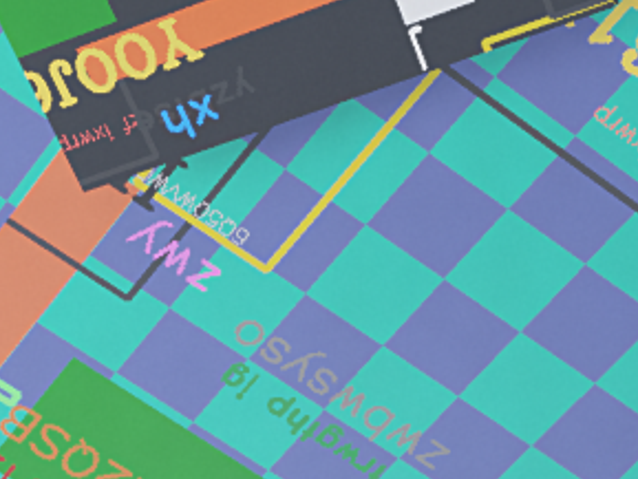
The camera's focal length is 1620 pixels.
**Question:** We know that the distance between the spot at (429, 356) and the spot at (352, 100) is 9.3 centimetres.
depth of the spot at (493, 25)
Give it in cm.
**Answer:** approx. 45.3 centimetres

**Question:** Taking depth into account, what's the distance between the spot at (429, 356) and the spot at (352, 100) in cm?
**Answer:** 9.3 centimetres

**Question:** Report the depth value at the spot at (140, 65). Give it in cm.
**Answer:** approx. 46.1 centimetres

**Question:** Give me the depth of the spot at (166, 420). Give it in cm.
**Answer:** approx. 54 centimetres

